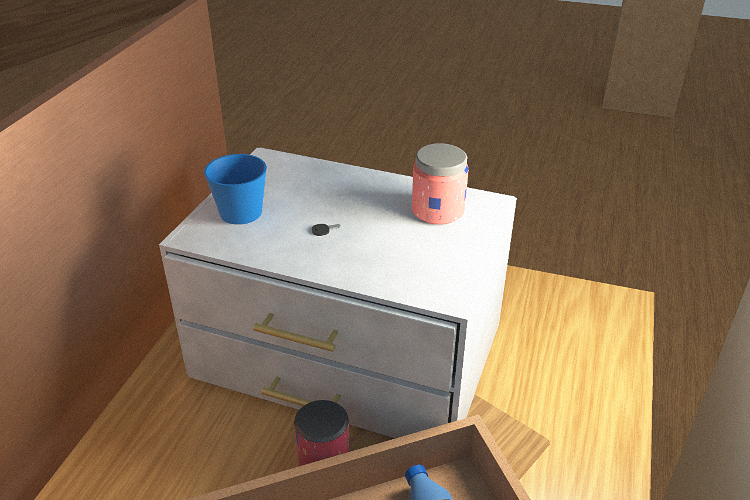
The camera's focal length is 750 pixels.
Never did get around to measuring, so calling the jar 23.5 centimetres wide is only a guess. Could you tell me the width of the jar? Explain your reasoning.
Depth ≈ 108.1 cm
Endpoints: (412, 182), (466, 185)
Size in the image = √((466 − 412)² + (185 − 182)²) = 54 px
Real size = depth × size in the image ÷ focal length = 108.1 × 54 ÷ 750 = 7.8 cm
